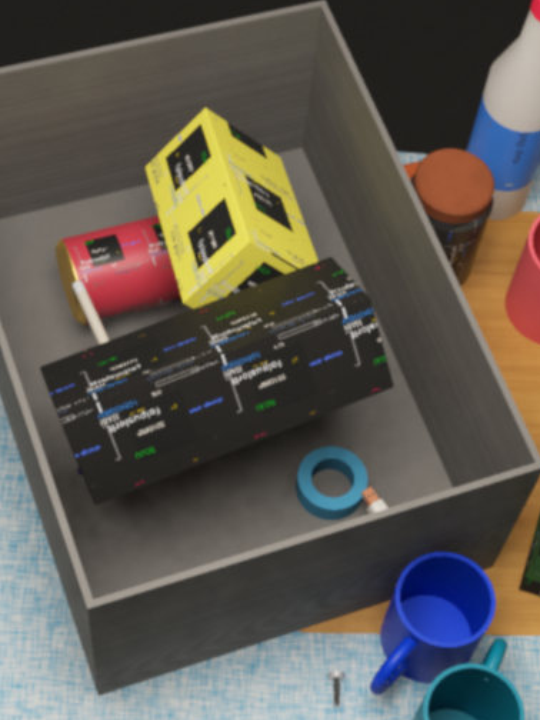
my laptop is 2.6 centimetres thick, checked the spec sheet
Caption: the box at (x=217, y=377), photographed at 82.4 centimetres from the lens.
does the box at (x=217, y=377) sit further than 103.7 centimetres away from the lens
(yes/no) no
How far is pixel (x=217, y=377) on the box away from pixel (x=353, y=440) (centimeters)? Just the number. 19.2
